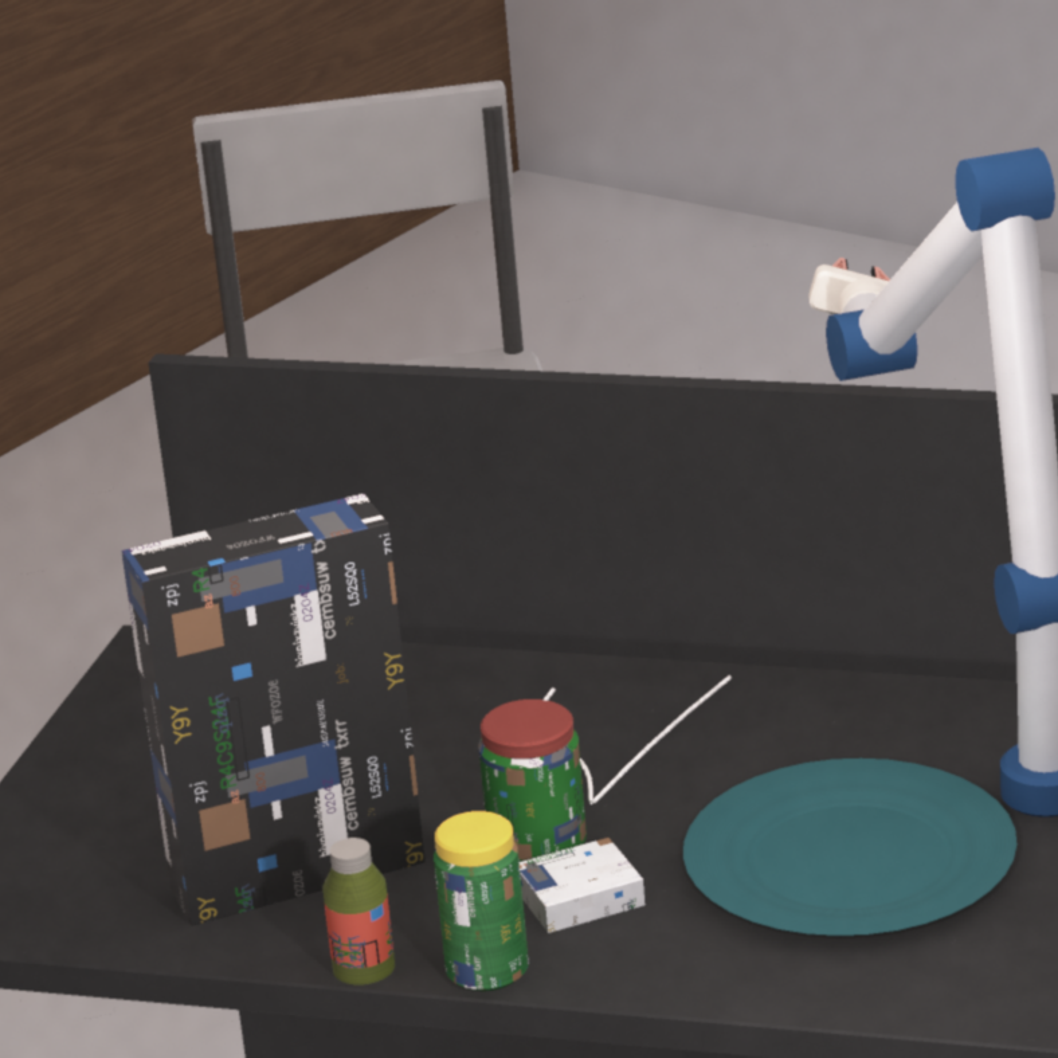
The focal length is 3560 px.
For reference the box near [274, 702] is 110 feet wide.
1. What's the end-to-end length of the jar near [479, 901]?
0.4 feet.
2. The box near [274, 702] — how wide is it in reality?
That 110 feet doesn't fit this picture. I'd estimate 0.7 feet.
